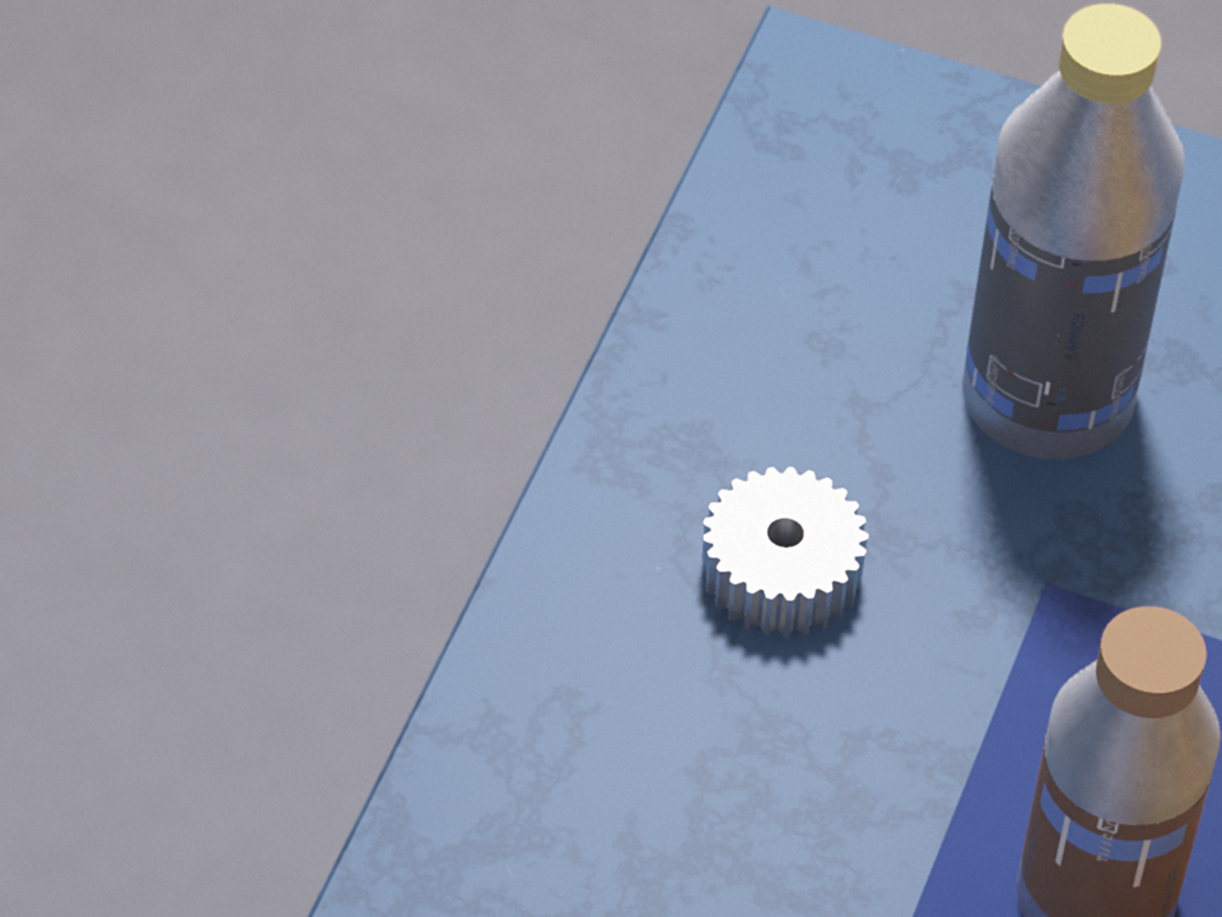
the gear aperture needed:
0.05 meters
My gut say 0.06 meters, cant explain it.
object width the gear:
0.05 meters
